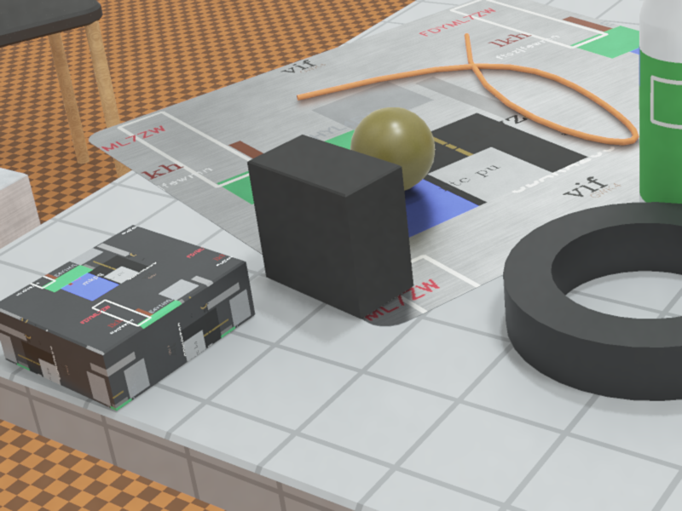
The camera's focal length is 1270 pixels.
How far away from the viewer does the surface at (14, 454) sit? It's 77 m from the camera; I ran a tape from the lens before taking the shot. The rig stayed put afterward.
It looks closer to 77 inches, so I'd double-check that 77 m.
